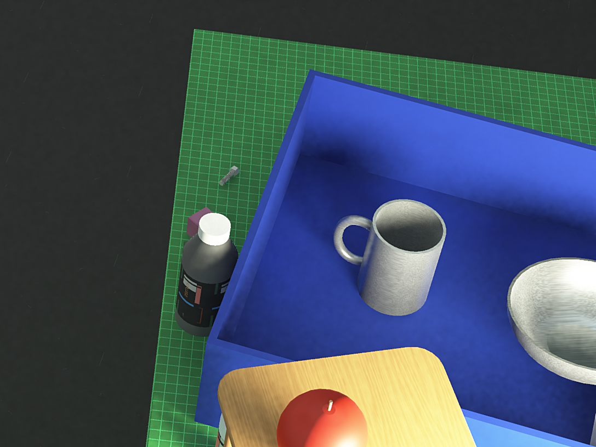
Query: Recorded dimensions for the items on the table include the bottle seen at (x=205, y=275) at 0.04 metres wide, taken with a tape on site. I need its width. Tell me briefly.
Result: The width across the bottle seen at (x=205, y=275) works out to 0.04 metres.
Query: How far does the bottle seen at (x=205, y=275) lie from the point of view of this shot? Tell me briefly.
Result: The bottle seen at (x=205, y=275) is at a depth of 1.26 metres.
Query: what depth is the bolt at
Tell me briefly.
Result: The bolt is at a depth of 1.43 metres.
